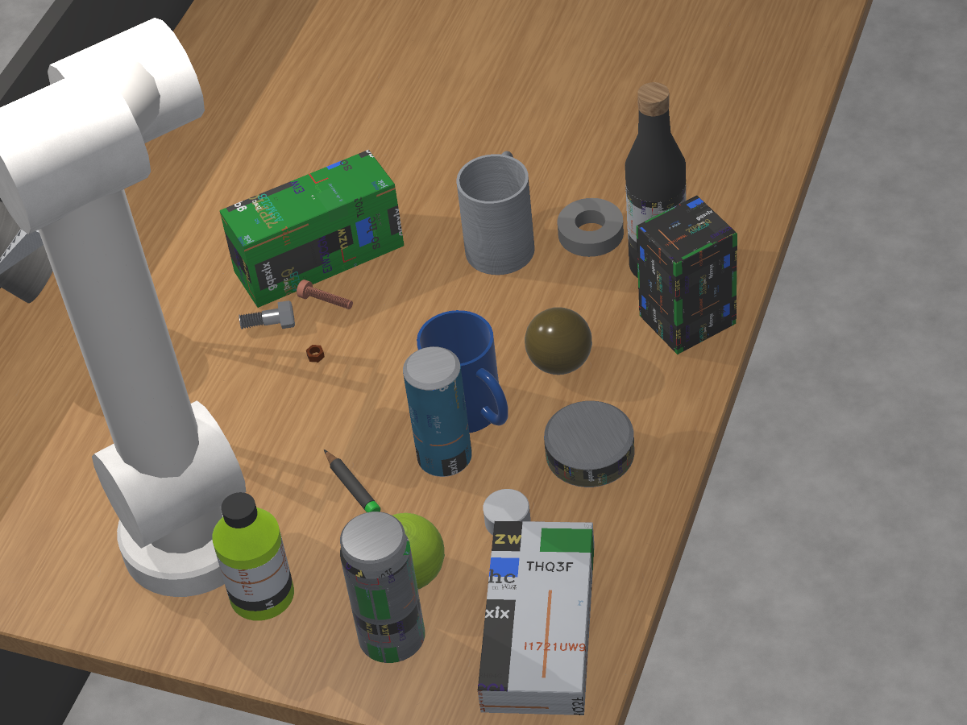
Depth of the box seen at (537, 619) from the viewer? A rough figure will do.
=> About 1.8 m.
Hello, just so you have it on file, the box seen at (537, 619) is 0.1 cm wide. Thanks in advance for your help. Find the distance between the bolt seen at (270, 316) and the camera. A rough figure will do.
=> About 2.1 m.
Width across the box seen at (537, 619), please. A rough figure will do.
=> I think there's been a mix-up: it looks like 0.1 m, not 0.1 cm.
